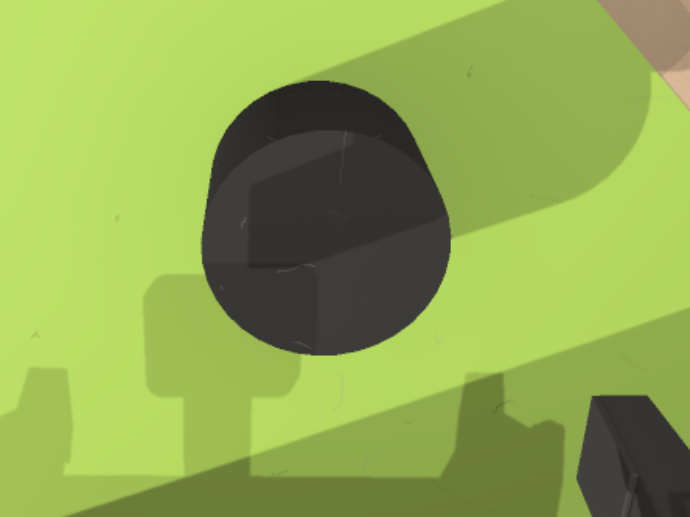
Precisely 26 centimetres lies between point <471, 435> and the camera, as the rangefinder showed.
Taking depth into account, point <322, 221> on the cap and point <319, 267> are 1.1 centimetres apart.
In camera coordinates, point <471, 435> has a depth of 26 centimetres.
